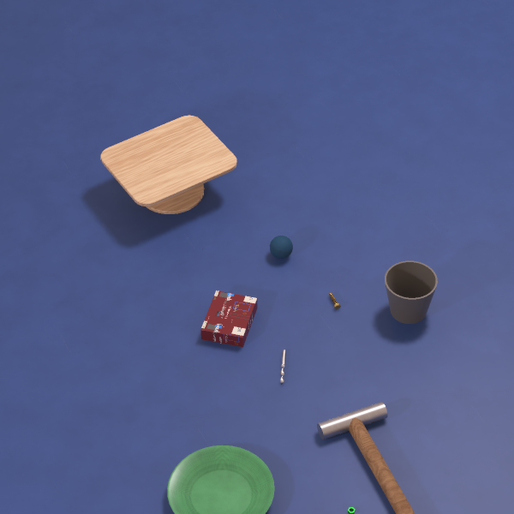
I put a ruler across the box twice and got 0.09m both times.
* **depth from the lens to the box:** 2.8m
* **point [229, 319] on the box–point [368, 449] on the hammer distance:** 0.4m
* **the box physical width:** 0.09m
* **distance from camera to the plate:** 2.57m
